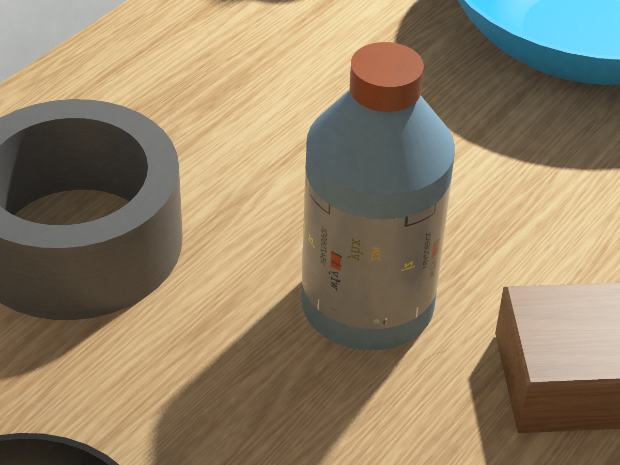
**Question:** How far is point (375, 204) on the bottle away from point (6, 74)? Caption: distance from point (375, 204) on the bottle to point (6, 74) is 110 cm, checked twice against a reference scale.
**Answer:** 110 cm

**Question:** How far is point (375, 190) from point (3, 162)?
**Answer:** 26.9 cm

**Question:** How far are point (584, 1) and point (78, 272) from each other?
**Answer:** 49.9 cm

